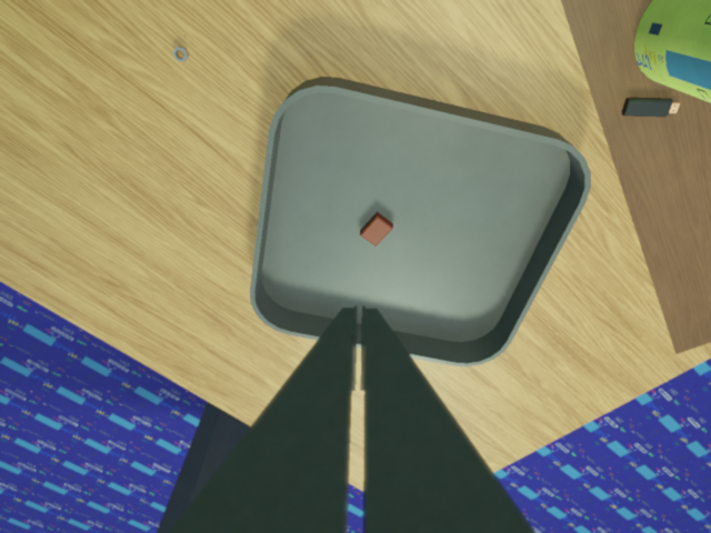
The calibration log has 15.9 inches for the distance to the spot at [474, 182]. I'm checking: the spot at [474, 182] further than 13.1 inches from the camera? Yes.
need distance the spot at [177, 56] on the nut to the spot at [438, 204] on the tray Approximately 9.6 inches.
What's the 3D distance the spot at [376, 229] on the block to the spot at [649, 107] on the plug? Approximately 9.3 inches.
